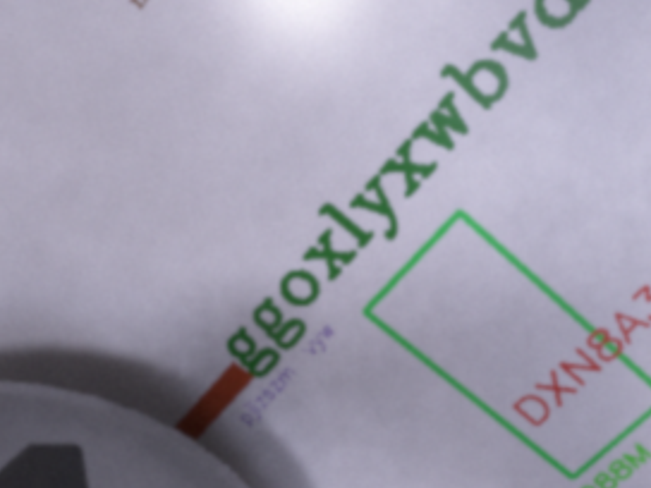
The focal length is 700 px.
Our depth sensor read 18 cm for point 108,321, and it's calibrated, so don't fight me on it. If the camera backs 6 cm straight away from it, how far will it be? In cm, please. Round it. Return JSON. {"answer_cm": 24}
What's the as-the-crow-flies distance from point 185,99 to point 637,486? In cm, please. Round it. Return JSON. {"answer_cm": 15}
